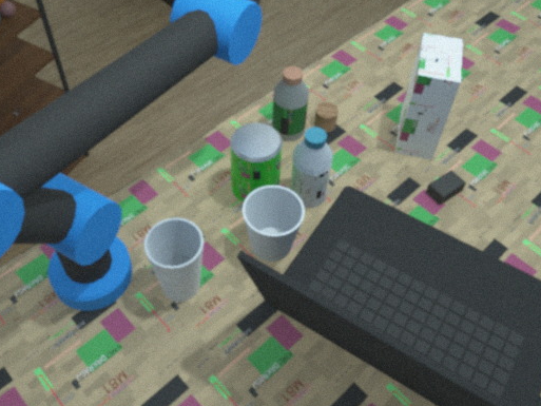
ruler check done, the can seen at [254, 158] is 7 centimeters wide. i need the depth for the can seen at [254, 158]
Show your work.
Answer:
True size ~ 7.0 cm (your figure)
Edges: (231, 162), (281, 162)
Size in pixels = 281 - 231 = 50 px
Focal length ~ 610 px
Distance = focal length * true size / size in pixels = 610 * 7.0 / 50 = 85.4 cm
